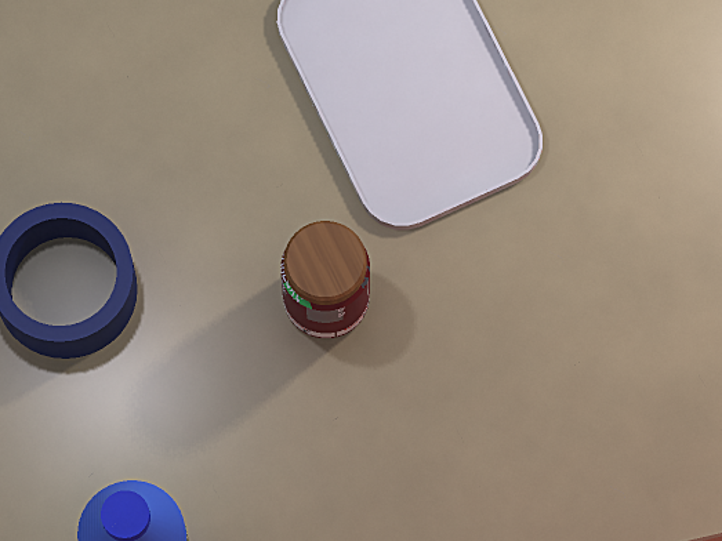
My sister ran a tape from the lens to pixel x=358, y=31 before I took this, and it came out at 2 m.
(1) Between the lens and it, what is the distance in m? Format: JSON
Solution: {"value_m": 2}
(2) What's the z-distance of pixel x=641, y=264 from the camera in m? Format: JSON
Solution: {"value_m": 2}
